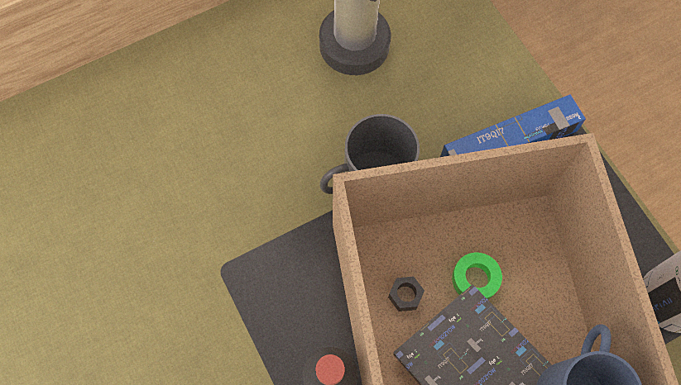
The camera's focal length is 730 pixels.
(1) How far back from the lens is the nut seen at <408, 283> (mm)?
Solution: 919 mm.
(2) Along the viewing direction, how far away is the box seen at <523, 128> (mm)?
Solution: 979 mm.
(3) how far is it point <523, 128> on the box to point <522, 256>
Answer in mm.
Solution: 172 mm.
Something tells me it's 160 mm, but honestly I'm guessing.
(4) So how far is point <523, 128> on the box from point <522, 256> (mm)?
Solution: 172 mm.
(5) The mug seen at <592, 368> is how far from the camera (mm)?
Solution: 821 mm.
